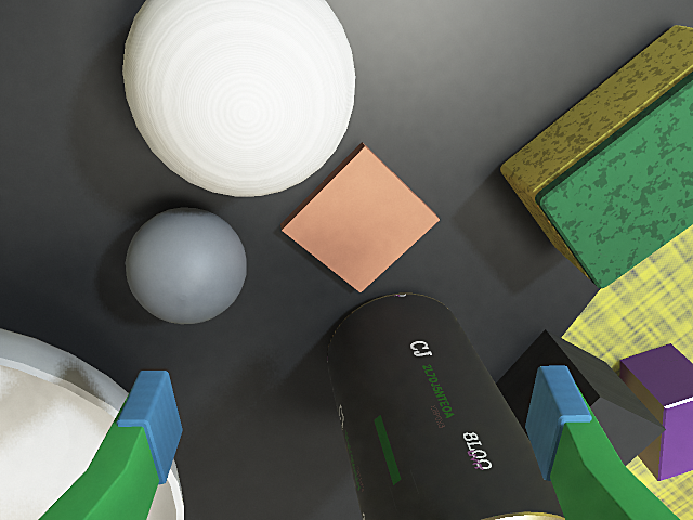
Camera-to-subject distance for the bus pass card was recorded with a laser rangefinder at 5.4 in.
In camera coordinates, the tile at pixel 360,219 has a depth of 8.9 in.
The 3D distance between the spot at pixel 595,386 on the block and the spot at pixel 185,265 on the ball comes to 7.3 in.
